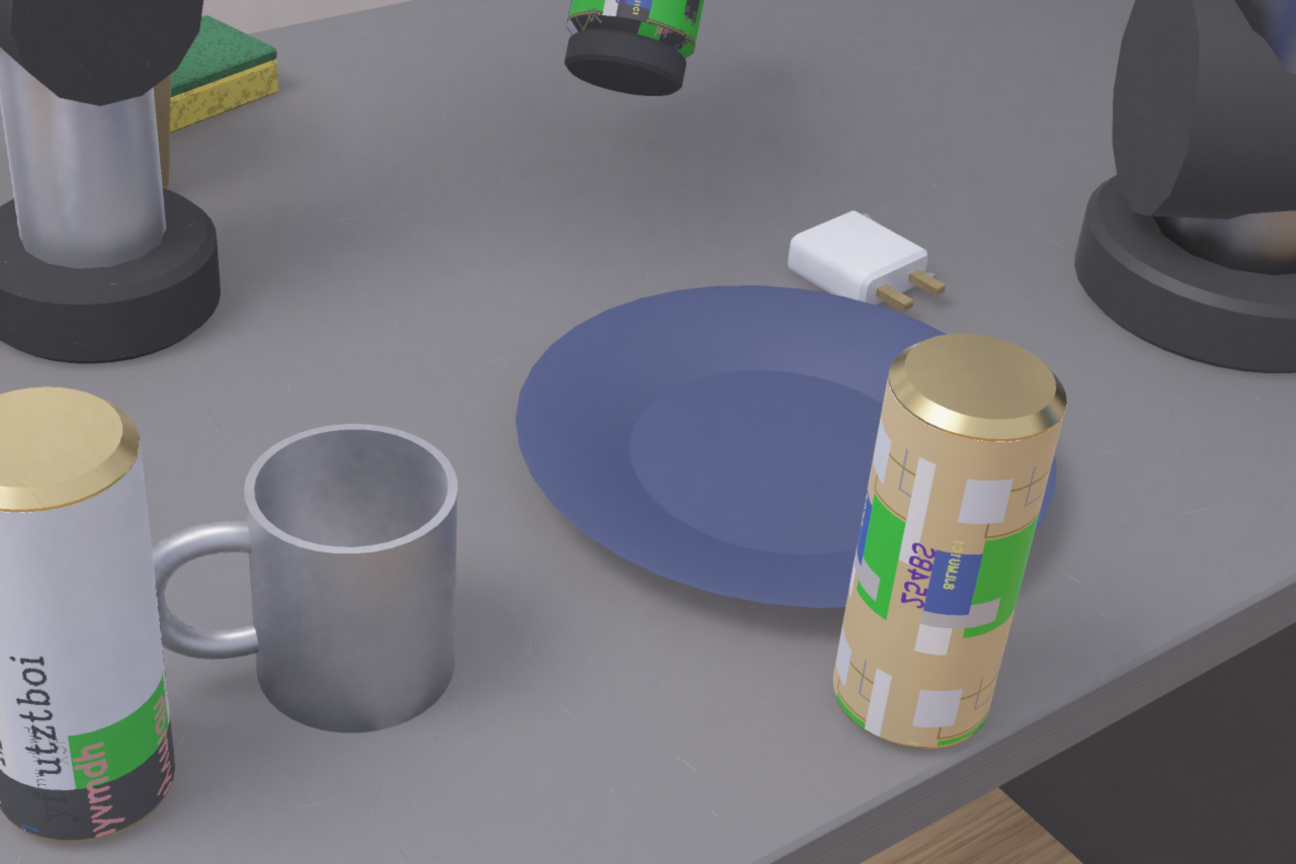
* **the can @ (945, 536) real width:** 5.1cm
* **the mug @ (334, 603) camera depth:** 56.1cm
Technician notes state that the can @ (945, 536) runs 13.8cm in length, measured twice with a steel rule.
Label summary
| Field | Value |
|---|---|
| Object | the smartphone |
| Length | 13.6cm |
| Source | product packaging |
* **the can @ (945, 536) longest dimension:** 13.8cm
